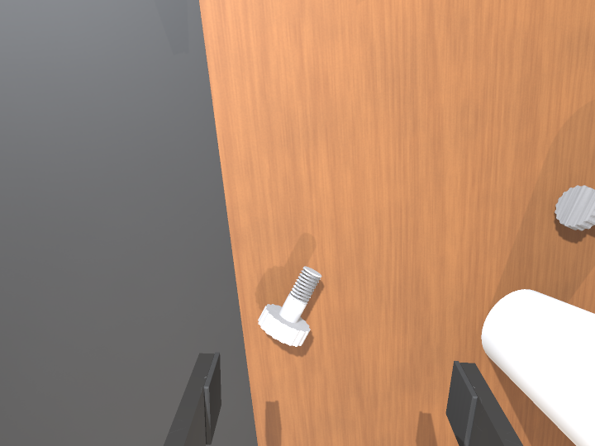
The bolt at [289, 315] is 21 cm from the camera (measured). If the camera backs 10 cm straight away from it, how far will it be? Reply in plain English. It works out to 31 cm.
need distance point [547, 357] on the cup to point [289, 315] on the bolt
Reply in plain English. Straight line: 13 cm.
